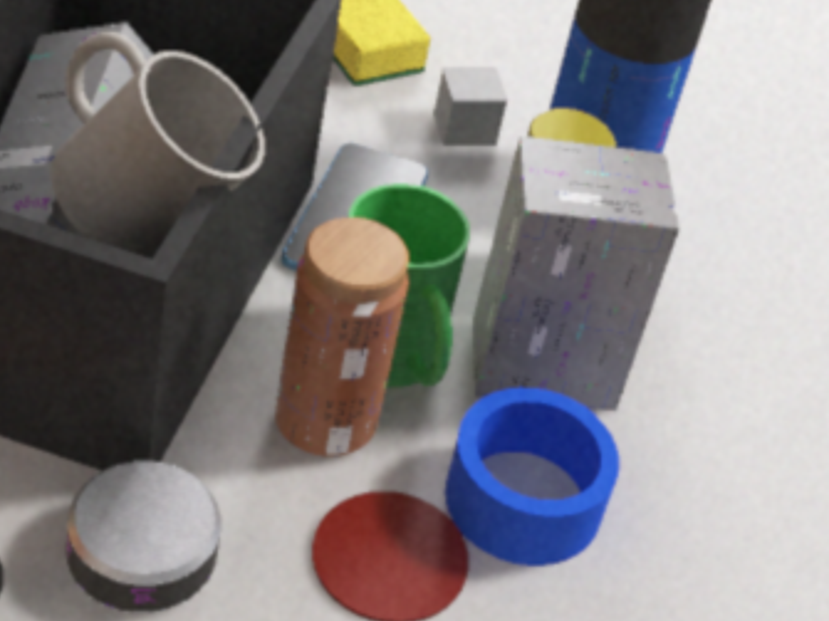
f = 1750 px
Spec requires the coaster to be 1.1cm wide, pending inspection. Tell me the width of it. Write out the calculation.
Distance ≈ 101.6 cm
Endpoints: (315, 533), (463, 582)
Apparent size = √((463 - 315)² + (582 - 533)²) = 156 px
Real size = distance · apparent size / focal length = 101.6 · 156 / 1750 = 9.1 cm
